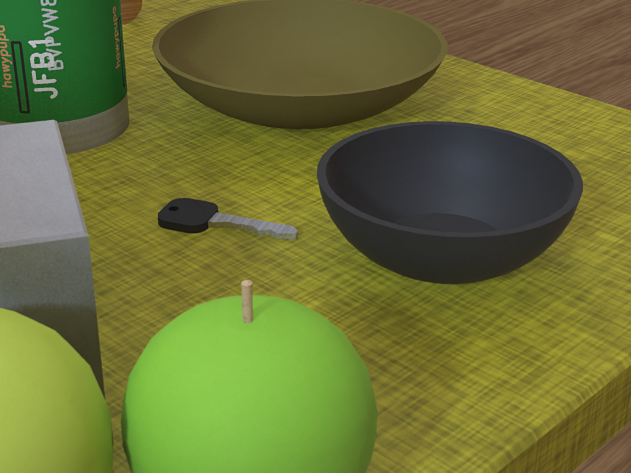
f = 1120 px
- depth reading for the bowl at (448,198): 425 mm.
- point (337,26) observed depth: 566 mm.
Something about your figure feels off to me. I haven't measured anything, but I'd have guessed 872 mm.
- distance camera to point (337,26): 566 mm.
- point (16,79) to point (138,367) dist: 229 mm.
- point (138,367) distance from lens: 264 mm.
